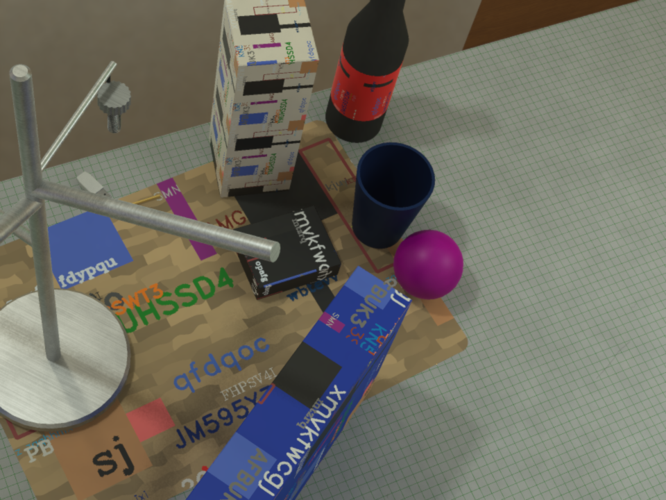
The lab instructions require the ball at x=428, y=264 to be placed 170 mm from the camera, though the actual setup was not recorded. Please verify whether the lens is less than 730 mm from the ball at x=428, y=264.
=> Nope.
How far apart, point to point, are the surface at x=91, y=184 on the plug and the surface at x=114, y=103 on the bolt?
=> 321 mm.
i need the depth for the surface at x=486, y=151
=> 1289 mm.
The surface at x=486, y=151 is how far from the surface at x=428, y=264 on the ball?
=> 203 mm.
